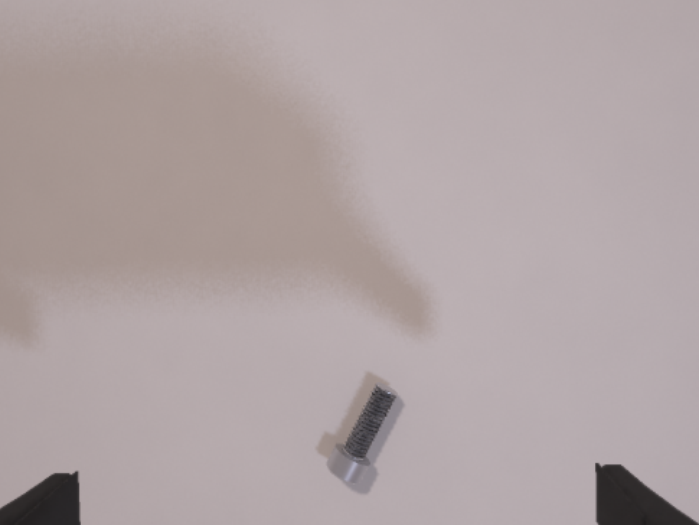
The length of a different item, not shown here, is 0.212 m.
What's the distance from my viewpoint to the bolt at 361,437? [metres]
The depth at the bolt at 361,437 is 0.216 m.
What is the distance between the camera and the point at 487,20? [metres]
The depth at the point at 487,20 is 0.217 m.
